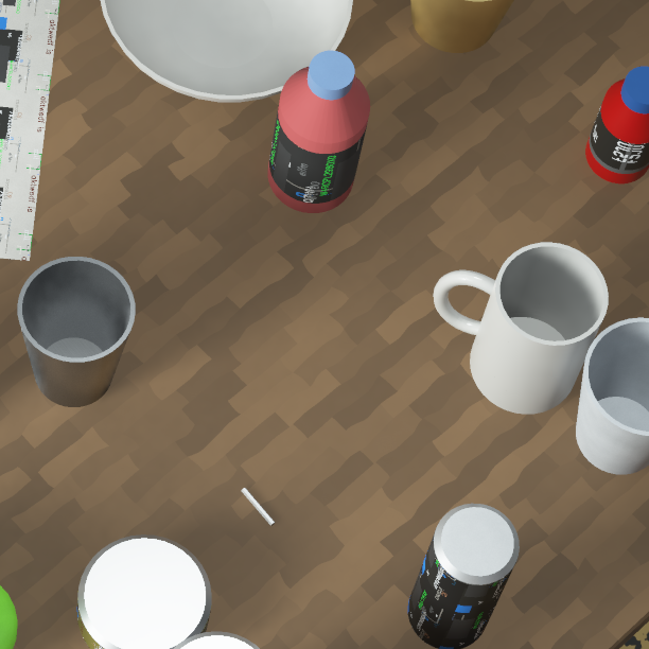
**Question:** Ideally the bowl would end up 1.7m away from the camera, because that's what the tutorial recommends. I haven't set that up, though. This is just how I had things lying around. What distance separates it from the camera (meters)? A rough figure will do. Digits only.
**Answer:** 2

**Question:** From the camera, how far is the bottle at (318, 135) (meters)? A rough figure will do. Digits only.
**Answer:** 1.8

